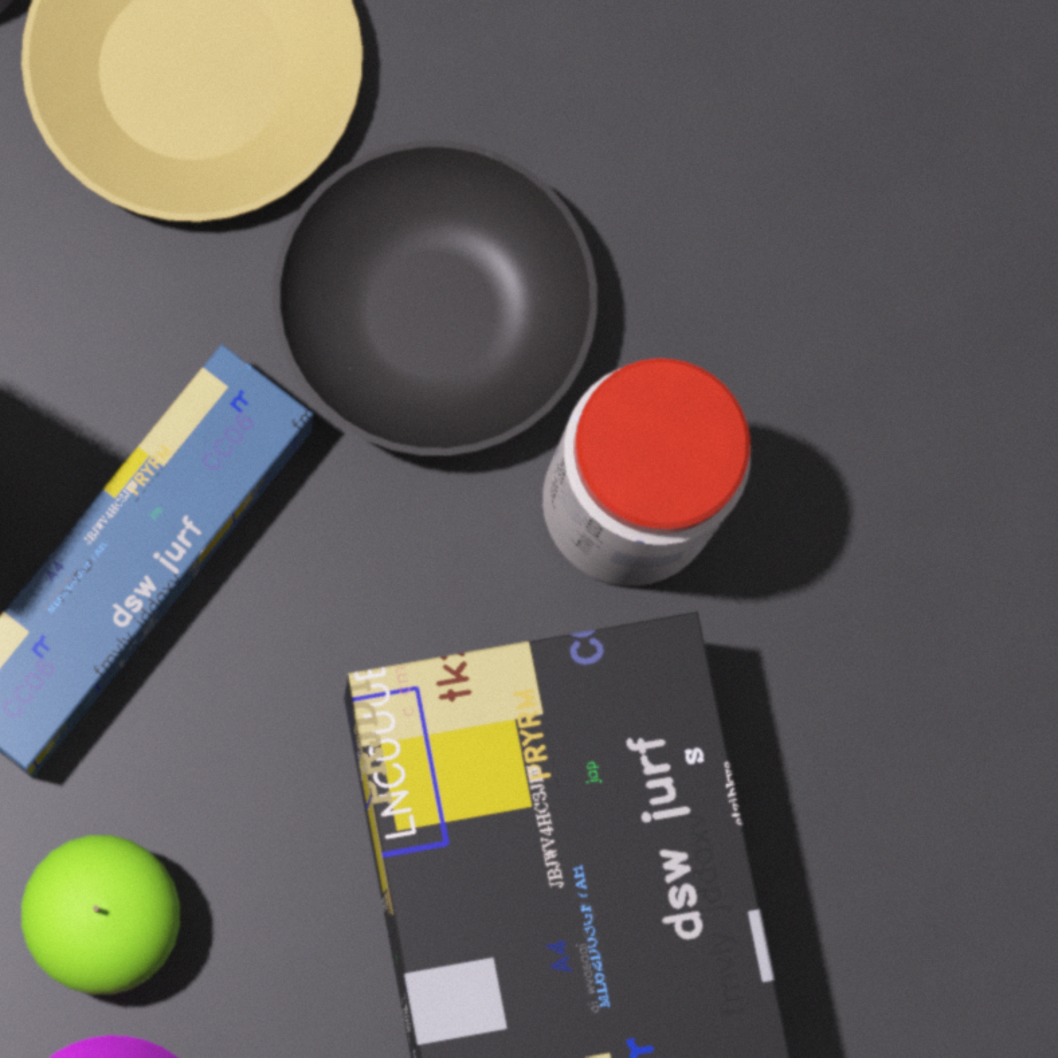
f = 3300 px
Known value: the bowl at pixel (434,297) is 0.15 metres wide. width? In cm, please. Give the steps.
True size ≈ 15.0 cm (given)
So the width is 15.0 cm.
